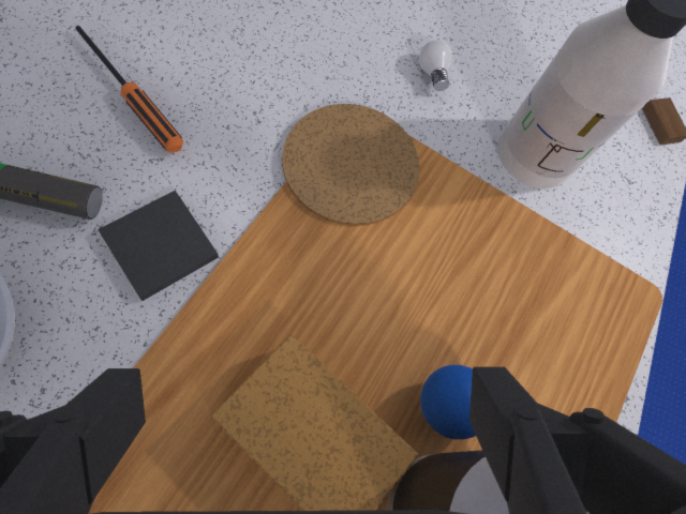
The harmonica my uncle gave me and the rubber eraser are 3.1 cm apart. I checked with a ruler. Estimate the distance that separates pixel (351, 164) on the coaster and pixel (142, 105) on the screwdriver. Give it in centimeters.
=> 14.2 centimeters
